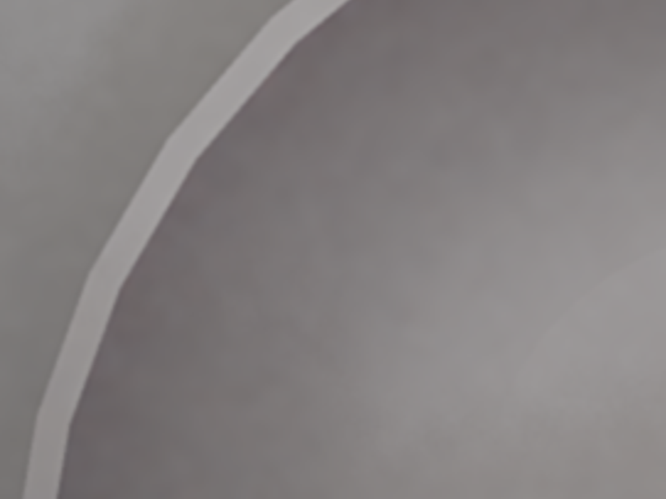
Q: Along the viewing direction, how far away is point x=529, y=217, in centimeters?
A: around 18.8 cm
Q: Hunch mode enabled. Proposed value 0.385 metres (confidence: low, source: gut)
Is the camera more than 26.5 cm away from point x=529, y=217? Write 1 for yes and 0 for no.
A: 0
